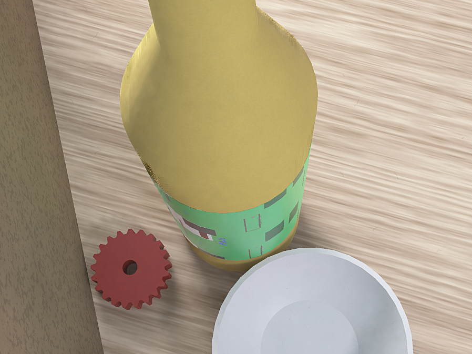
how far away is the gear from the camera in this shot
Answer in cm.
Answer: 41.6
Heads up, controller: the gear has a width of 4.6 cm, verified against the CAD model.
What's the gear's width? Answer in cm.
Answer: 4.6
